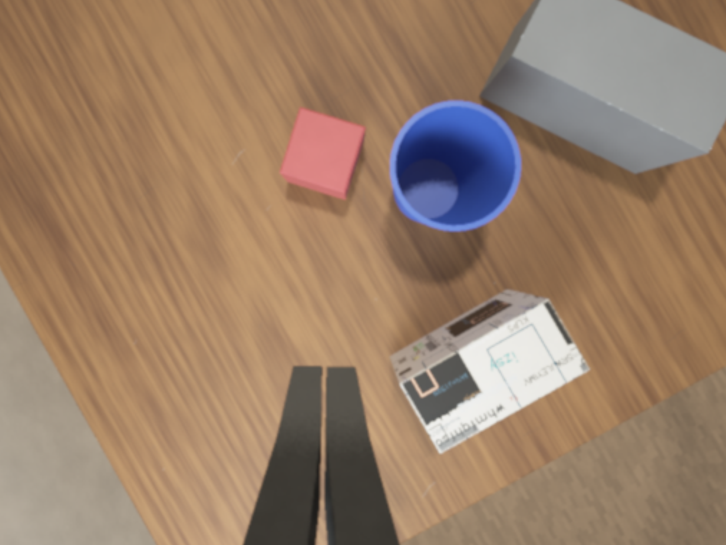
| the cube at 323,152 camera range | 14.2 inches. |
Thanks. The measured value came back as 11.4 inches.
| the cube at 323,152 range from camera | 11.4 inches. |
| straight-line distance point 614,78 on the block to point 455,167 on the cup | 3.7 inches. |
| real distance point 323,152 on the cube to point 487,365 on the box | 5.6 inches. |
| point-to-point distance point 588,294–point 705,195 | 3.7 inches. |
